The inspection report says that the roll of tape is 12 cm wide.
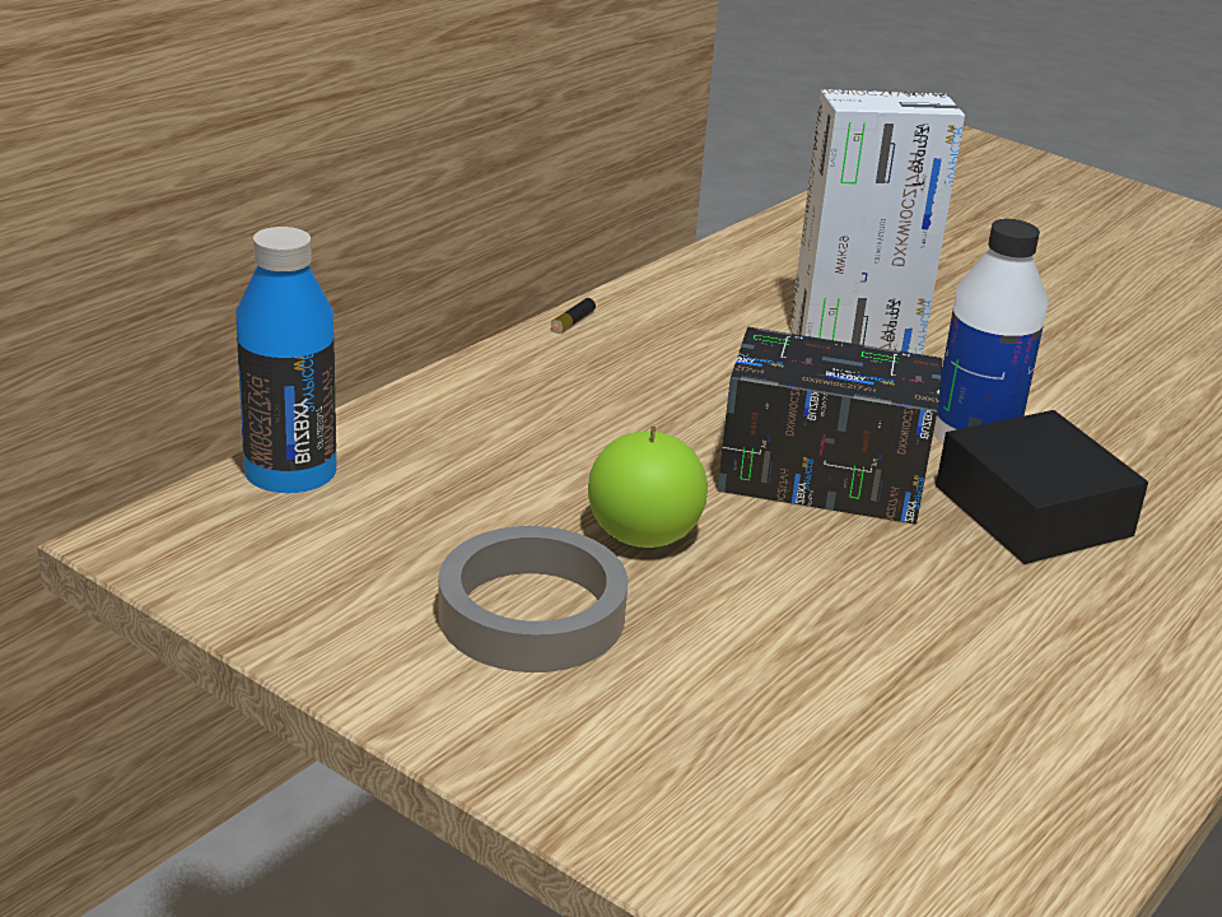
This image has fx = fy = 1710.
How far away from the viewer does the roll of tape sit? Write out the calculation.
Physical size ≈ 12.0 cm, as given
Opposite edges: (438, 599), (625, 599)
Size in the image = 625 - 438 = 187 px
Distance from the camera = focal length * physical size / size in the image = 1710 * 12.0 / 187 = 109.7 cm
